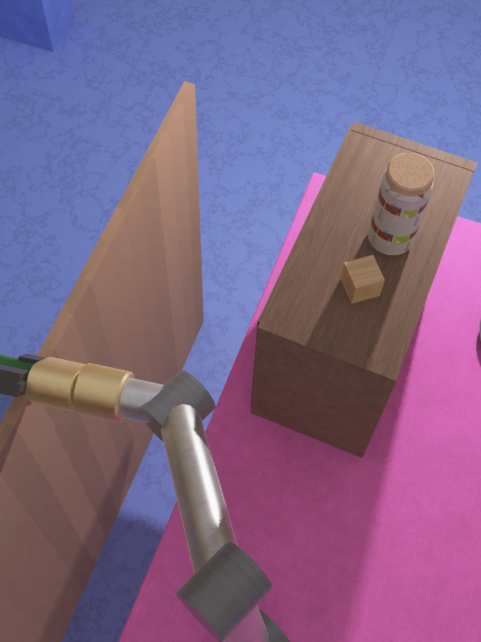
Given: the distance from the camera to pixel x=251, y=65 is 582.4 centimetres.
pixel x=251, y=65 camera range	582.4 centimetres
